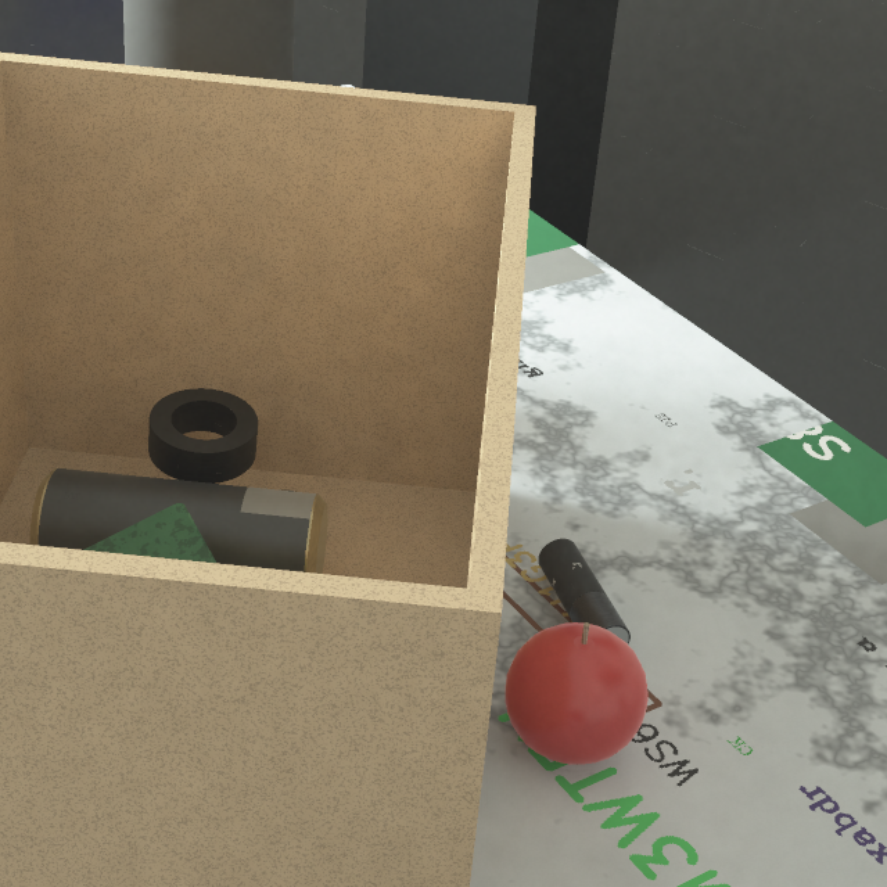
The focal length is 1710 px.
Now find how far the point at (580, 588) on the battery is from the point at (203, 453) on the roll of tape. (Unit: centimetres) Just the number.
19.2
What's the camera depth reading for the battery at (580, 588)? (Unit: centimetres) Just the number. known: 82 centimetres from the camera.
82
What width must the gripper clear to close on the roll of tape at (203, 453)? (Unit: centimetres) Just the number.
5.1
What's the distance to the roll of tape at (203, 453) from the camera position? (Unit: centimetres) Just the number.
80.9
